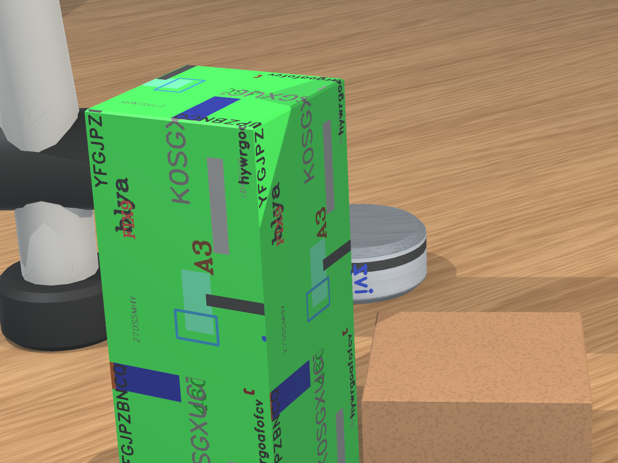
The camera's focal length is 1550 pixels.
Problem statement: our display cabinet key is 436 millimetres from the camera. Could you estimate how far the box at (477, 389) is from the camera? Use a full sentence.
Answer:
The camera sees the box at (477, 389) at a depth of 668 millimetres.
